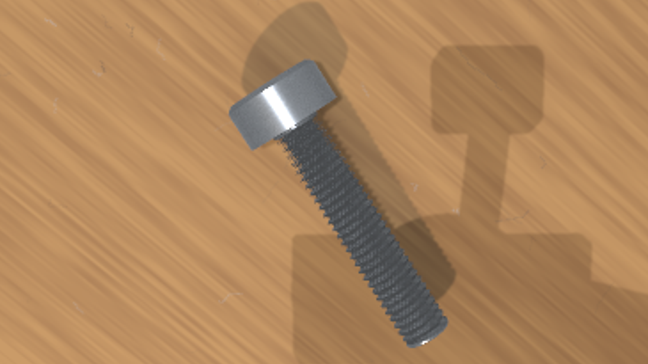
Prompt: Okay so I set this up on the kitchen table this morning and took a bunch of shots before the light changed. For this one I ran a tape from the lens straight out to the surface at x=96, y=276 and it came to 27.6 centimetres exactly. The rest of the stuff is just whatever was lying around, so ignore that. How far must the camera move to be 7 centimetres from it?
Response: 20.6 centimetres

